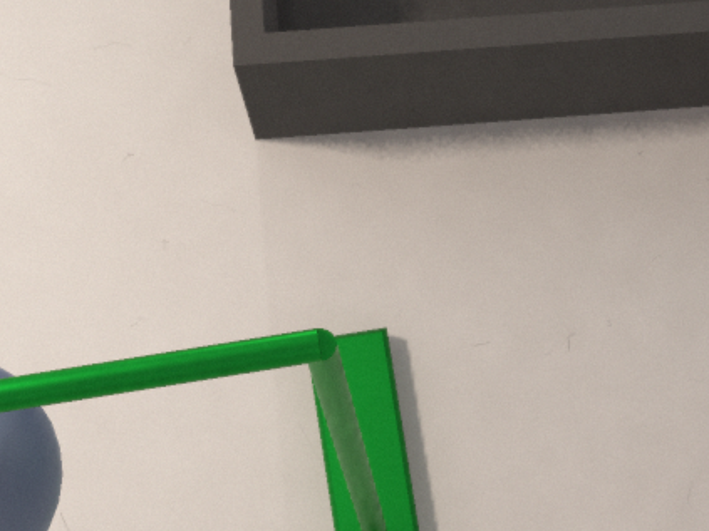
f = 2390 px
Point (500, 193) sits 89.9 cm from the camera.
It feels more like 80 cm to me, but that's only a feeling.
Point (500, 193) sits 89.9 cm from the camera.
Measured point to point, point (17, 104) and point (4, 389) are 35.2 cm apart.
